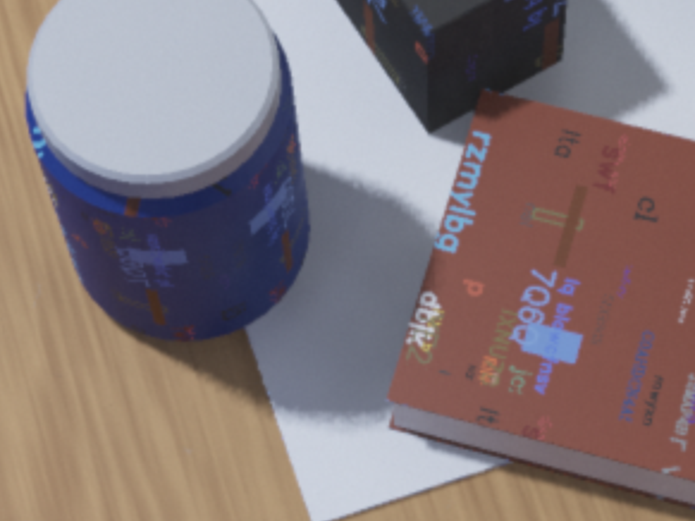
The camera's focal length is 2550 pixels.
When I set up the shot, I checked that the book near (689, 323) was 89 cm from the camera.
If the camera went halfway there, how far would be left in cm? 44.5cm
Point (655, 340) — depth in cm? 88.8cm
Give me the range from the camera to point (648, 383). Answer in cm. 88.1cm
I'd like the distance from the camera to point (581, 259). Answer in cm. 90.2cm
